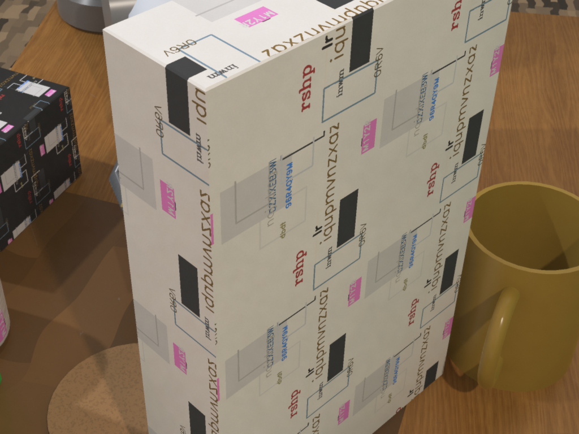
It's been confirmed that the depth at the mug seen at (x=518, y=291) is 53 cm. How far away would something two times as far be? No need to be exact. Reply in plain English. Going by the figure you gave, it's 106 cm.
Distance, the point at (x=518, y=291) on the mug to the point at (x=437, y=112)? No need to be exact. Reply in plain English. I get 15 cm.
